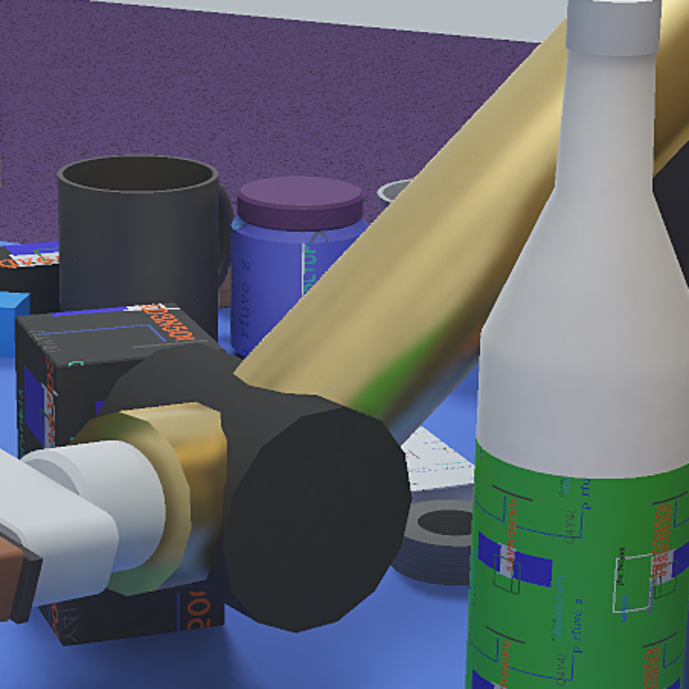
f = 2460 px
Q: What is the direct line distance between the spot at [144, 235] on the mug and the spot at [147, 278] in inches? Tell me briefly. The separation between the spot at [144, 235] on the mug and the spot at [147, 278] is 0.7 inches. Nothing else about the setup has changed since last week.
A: Straight line: 0.7 inches.
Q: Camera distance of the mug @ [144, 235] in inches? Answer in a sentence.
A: The depth is 38.9 inches.
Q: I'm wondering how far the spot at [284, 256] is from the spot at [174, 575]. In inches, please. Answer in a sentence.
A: It comes to 14.1 inches.
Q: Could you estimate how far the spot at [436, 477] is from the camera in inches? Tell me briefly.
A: Depth: 34.2 inches.
